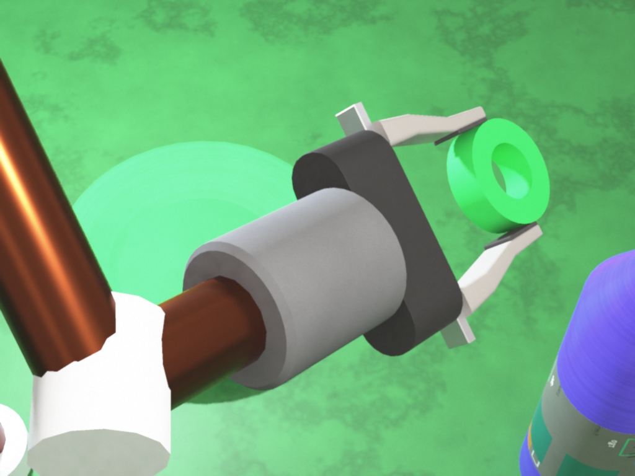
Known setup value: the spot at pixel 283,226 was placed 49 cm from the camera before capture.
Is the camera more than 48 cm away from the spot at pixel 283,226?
yes

